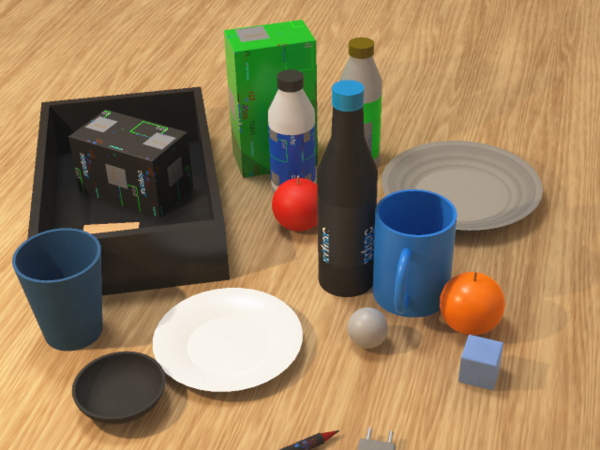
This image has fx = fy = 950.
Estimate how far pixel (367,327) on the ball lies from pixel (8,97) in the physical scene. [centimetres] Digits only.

71.5

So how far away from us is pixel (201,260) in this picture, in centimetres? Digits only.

100.3

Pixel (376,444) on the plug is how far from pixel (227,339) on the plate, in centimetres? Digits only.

20.2

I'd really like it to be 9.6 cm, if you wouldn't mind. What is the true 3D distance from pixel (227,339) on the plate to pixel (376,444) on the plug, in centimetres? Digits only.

20.2

